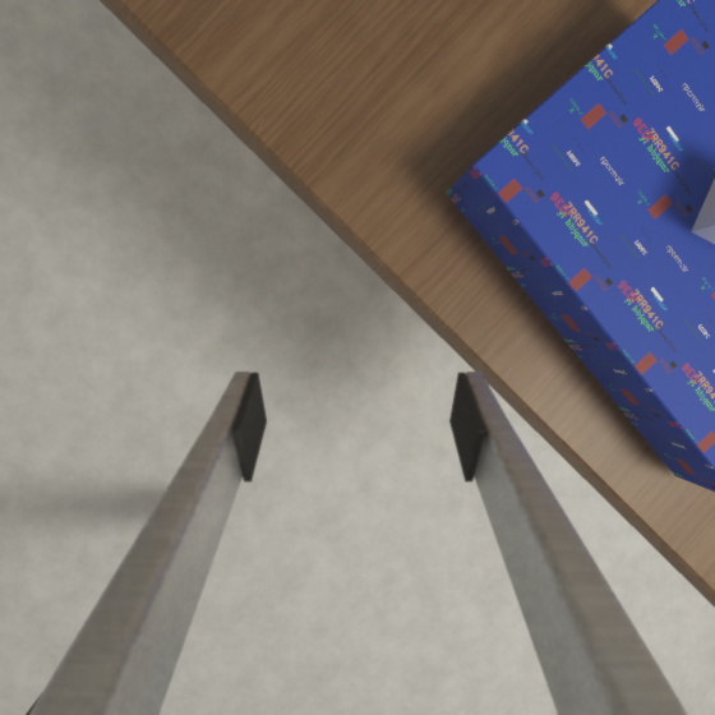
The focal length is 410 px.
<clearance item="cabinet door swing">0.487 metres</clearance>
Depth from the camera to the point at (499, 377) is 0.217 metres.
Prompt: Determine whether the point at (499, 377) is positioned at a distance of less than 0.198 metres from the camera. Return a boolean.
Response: False

